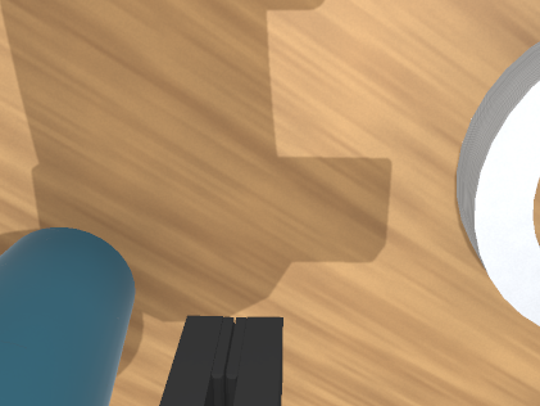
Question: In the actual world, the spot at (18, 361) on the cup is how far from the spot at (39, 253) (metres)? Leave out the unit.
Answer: 0.055

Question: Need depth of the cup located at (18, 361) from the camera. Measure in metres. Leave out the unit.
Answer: 0.161

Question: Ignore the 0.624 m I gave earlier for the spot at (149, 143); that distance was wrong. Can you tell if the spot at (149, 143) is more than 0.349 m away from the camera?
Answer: no

